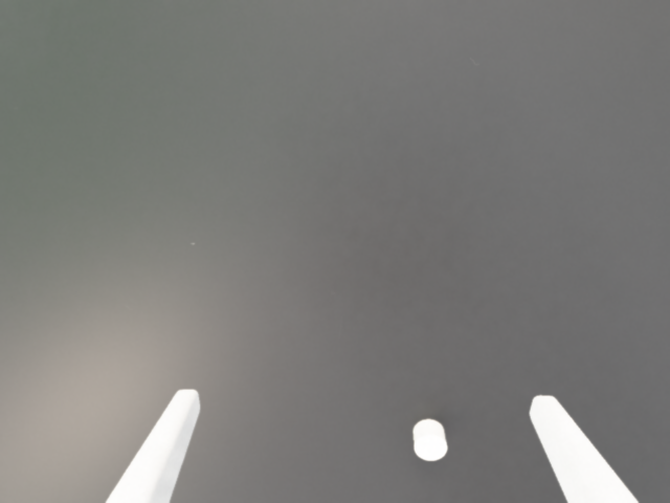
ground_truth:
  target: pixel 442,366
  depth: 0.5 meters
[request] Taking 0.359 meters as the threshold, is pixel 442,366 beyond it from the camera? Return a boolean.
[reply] true
